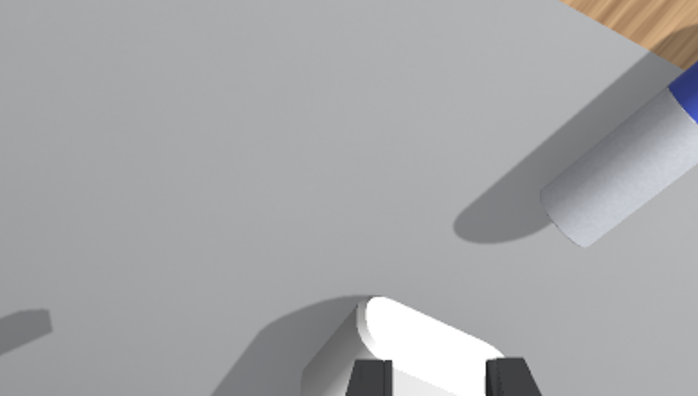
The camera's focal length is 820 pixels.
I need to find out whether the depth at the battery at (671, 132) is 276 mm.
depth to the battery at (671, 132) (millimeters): 142
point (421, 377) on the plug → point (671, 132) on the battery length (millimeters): 70
